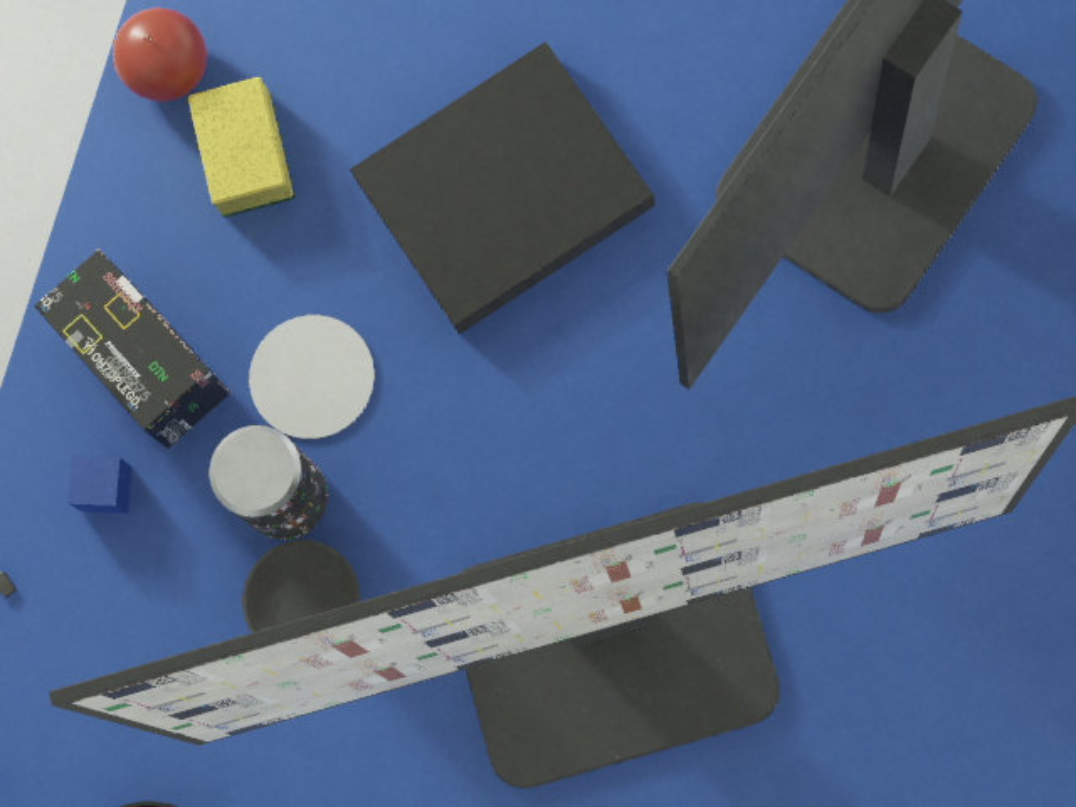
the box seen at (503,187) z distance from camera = 5.9 feet.
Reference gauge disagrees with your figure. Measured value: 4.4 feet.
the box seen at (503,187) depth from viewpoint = 4.4 feet.
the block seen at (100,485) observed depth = 4.3 feet.
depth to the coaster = 4.4 feet.
